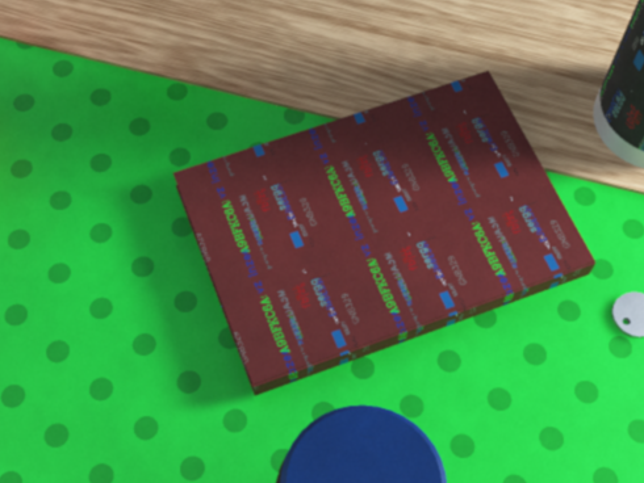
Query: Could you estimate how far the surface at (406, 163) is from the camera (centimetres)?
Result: 55.4
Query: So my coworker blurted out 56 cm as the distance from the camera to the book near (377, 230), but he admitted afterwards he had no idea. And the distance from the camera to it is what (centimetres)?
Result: 53.7
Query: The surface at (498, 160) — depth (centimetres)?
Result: 55.6
